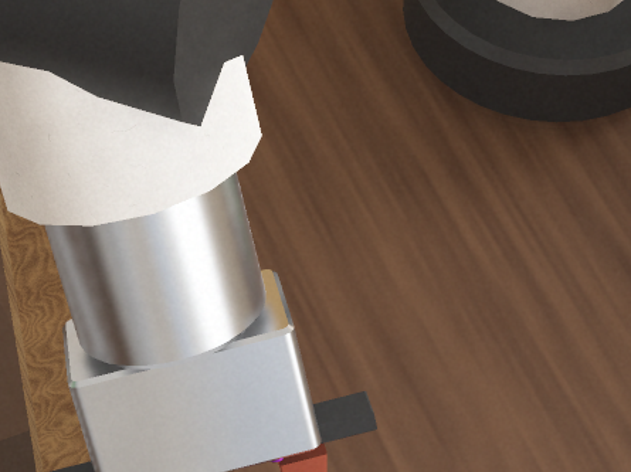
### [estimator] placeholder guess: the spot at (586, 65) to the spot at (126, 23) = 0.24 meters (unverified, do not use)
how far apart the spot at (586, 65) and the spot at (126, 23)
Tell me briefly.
The spot at (586, 65) and the spot at (126, 23) are 0.359 meters apart.

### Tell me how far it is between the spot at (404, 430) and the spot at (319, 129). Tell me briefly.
The straight-line distance between the spot at (404, 430) and the spot at (319, 129) is 0.136 meters.

